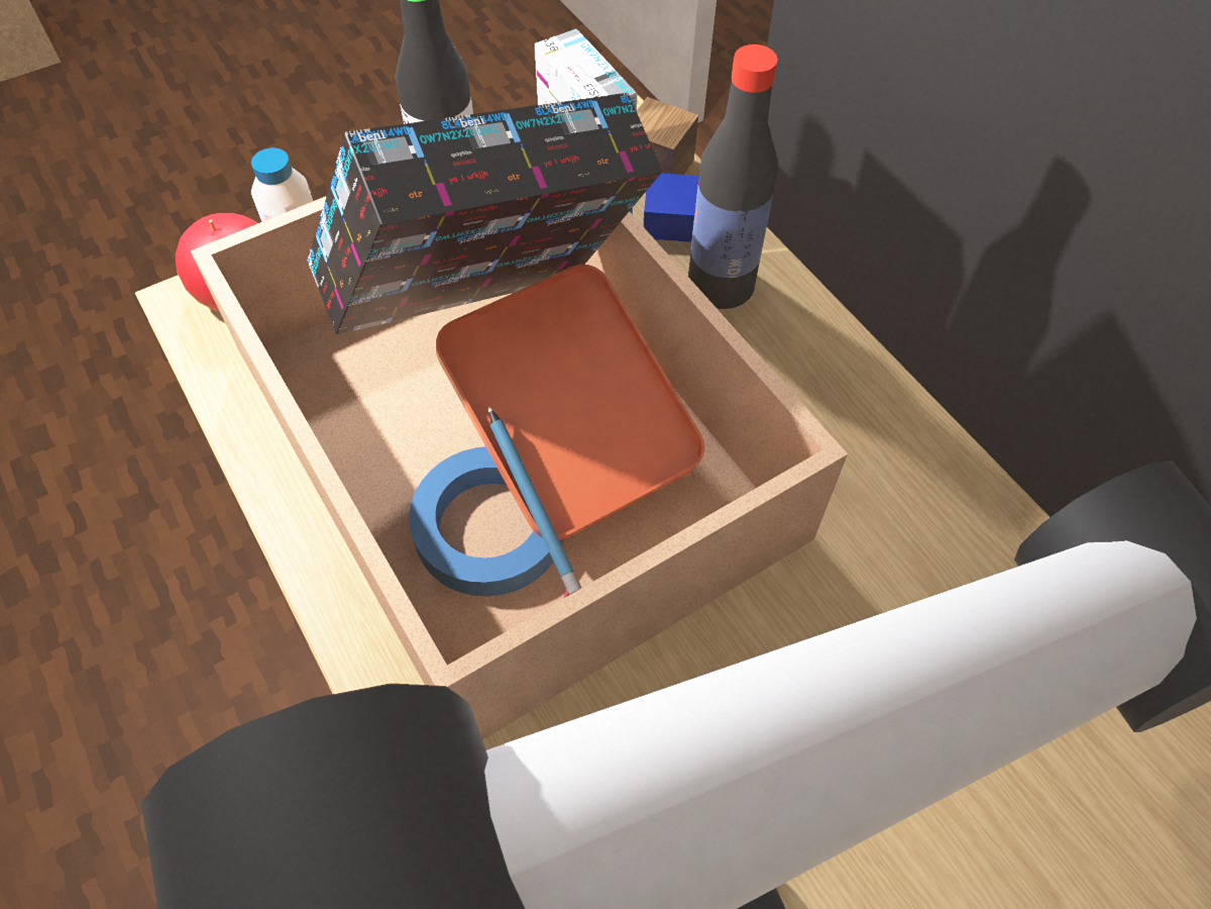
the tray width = 145 mm
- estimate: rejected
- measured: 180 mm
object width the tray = 180 mm
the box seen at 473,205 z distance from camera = 732 mm
